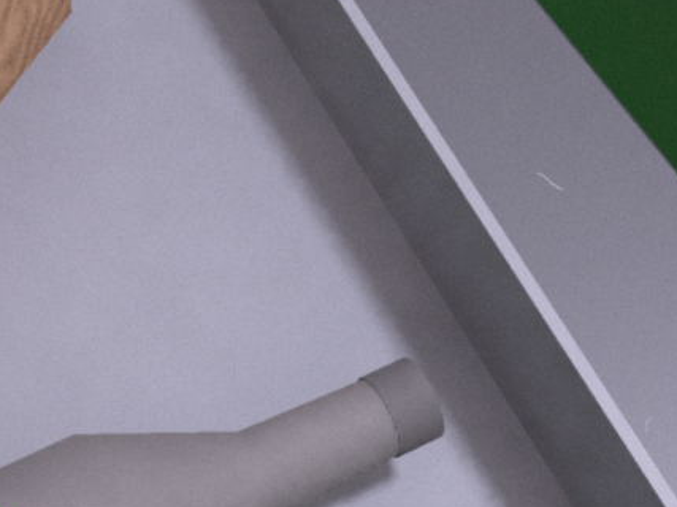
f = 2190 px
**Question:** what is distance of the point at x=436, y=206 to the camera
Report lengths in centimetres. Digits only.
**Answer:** 78.8

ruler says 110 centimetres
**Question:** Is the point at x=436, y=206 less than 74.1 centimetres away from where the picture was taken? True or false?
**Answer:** false

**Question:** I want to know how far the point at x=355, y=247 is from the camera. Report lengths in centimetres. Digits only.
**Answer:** 115.5

